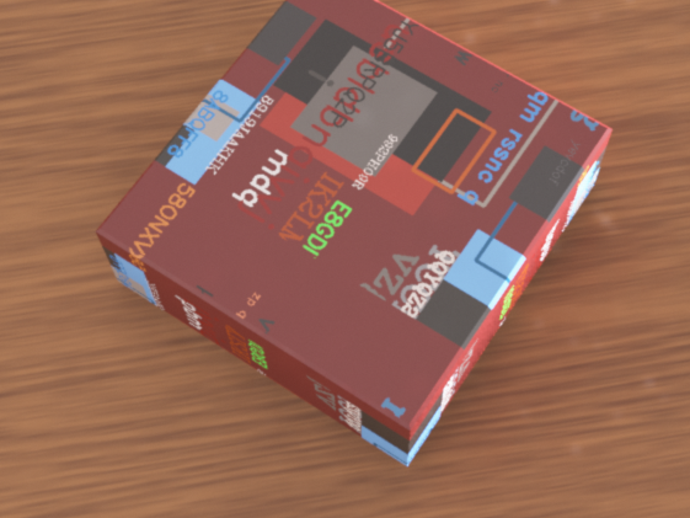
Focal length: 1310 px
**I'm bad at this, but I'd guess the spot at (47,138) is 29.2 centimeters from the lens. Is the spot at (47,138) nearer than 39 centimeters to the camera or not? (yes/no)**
yes

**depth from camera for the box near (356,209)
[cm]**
26.7

